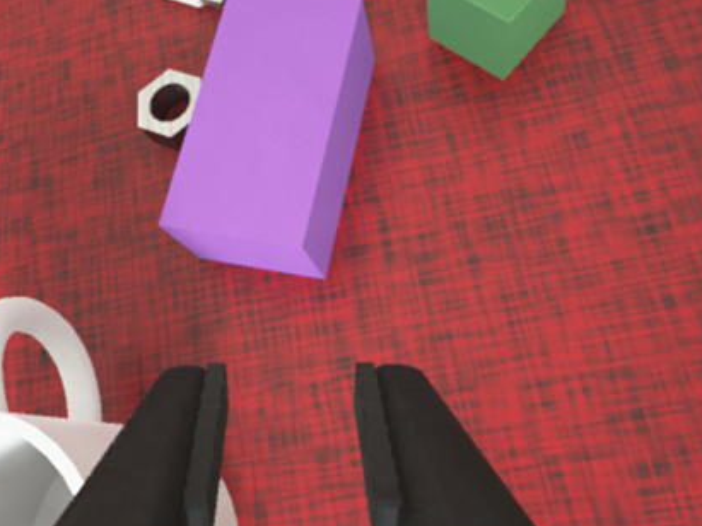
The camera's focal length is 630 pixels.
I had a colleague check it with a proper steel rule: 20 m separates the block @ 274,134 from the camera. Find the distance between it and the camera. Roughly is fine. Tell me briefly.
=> I think there's been a mix-up: it looks like 20 cm, not 20 m.
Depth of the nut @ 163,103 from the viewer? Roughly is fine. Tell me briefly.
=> Its depth is about 24 cm.
